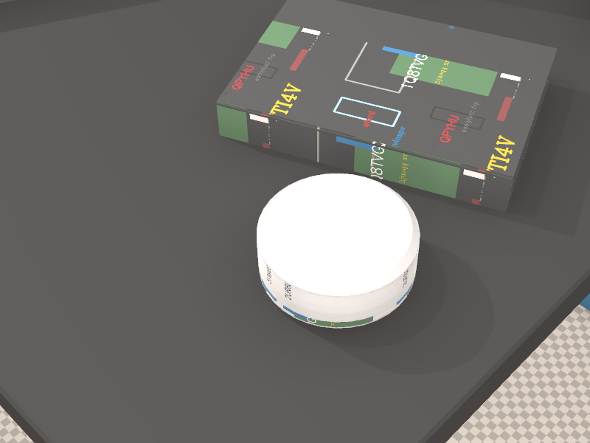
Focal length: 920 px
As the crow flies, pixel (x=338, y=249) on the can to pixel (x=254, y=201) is 8.9 centimeters.
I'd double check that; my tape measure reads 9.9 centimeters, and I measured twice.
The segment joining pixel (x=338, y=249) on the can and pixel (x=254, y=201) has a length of 9.9 centimeters.
